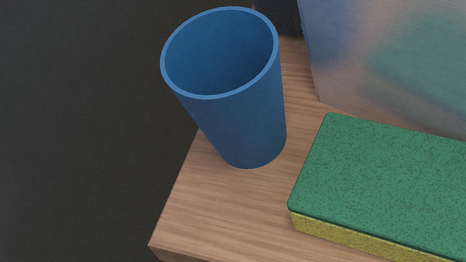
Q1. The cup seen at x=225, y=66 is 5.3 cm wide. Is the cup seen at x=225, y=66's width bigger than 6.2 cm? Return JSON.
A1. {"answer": false}

